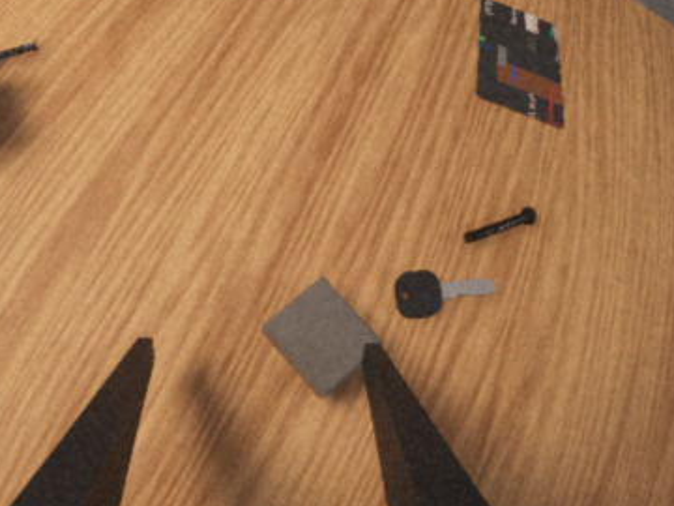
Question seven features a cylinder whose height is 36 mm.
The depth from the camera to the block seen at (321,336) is 172 mm.
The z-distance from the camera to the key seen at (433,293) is 199 mm.
